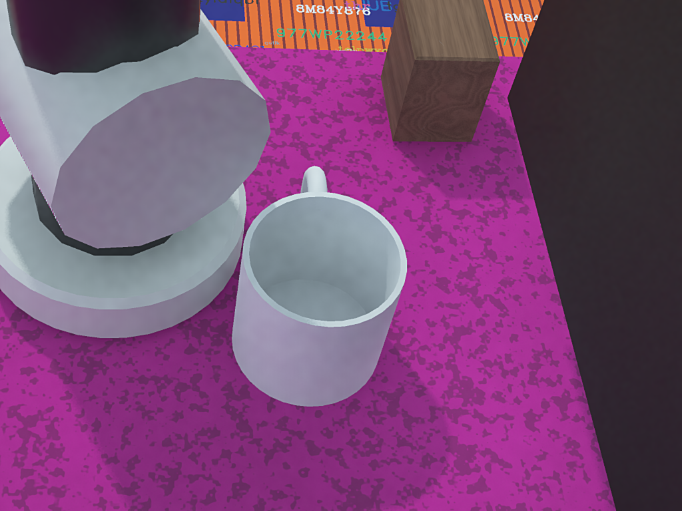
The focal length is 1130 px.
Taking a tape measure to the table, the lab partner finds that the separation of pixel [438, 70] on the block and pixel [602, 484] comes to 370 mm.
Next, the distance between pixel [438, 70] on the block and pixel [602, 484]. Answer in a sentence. Going straight from pixel [438, 70] on the block to pixel [602, 484] covers 370 mm.
